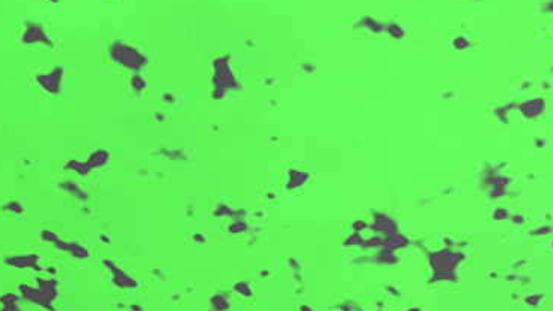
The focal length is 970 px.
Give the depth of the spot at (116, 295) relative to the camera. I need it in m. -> The depth is 0.248 meters.
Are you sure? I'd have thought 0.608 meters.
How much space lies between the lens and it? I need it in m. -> It's 0.248 meters away.
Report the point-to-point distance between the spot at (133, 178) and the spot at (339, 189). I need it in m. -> About 0.047 meters, straight-line.
